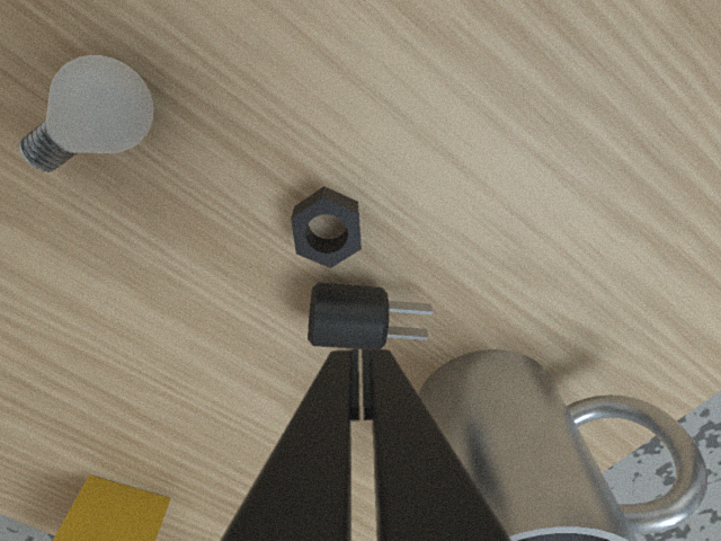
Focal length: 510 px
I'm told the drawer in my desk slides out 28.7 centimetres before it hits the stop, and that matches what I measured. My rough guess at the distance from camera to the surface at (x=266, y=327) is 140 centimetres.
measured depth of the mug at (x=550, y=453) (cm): 18.5
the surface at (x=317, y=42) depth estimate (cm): 17.7
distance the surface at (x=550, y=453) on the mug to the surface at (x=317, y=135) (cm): 14.5
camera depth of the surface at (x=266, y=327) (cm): 23.2
